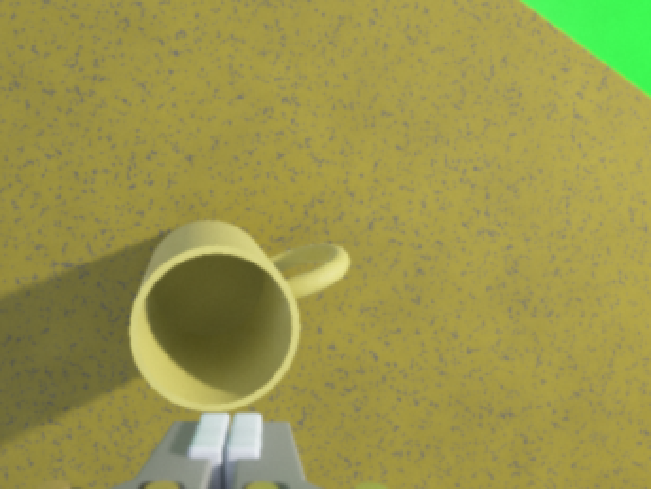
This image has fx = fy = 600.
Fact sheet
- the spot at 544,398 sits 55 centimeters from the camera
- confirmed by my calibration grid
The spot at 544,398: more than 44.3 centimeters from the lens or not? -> Yes.
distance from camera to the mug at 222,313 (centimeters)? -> 46.9
